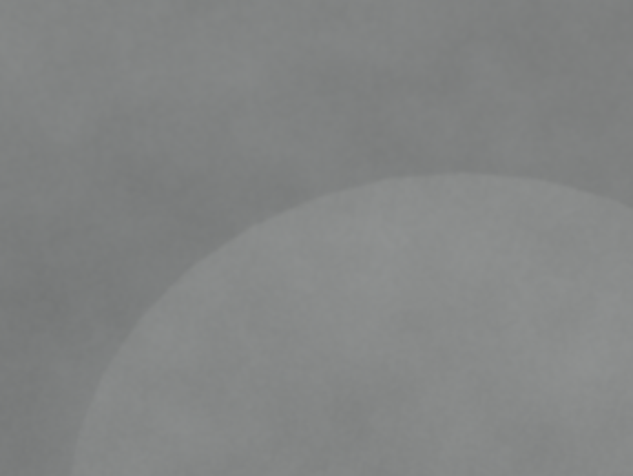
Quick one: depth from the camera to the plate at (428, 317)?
It's 12.6 cm away.
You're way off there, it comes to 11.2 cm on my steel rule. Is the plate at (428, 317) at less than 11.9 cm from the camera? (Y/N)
Y
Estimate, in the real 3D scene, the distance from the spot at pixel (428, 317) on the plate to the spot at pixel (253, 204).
2.6 cm
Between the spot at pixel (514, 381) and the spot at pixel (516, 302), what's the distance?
1.1 cm
